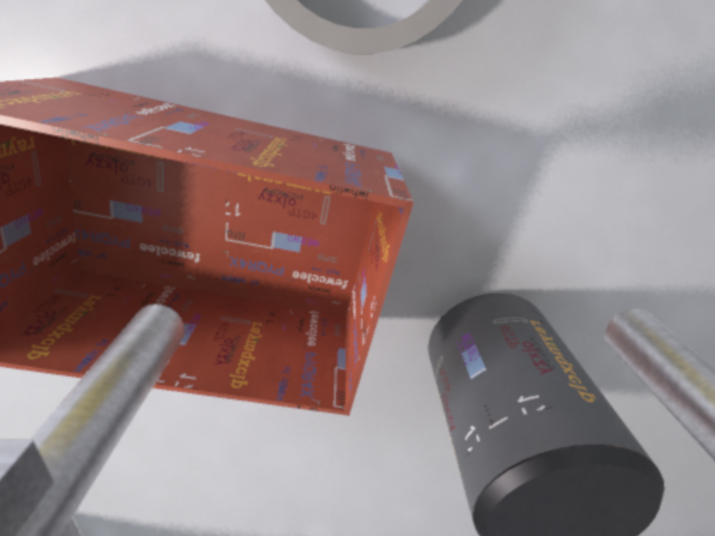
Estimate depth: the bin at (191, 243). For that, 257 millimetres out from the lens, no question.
257 millimetres
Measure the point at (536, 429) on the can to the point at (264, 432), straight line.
244 millimetres
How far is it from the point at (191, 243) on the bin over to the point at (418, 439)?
256 millimetres
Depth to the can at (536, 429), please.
182 millimetres
